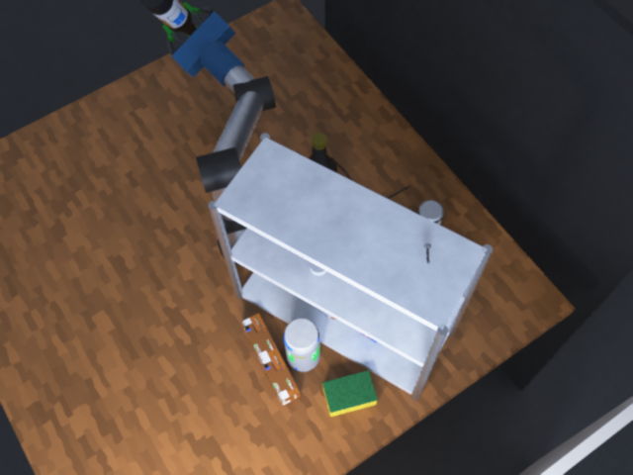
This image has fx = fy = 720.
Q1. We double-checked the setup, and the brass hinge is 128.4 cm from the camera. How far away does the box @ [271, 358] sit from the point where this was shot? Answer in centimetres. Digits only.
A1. 151.2

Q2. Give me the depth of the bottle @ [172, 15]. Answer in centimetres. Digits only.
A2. 158.3

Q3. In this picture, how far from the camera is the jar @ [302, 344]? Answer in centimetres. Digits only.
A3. 141.1

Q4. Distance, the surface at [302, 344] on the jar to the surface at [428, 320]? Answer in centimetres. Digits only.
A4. 34.4

